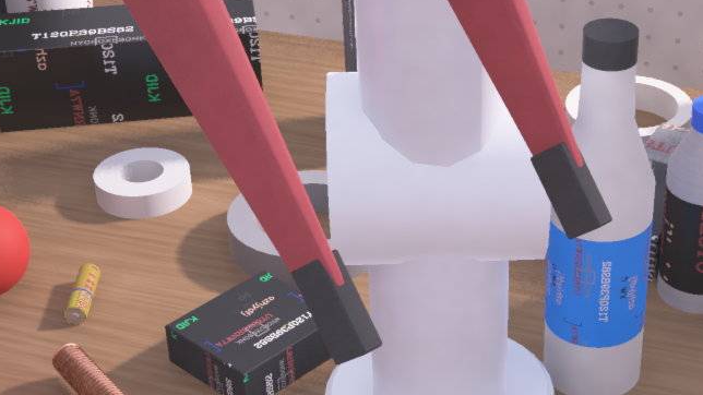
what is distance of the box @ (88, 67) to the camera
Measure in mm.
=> 1183 millimeters
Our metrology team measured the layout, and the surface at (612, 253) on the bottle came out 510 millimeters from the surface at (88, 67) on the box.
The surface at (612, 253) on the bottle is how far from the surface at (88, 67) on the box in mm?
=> 510 millimeters
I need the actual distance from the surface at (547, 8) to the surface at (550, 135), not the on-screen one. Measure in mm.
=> 1218 millimeters
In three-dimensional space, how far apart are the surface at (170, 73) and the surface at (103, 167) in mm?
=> 774 millimeters
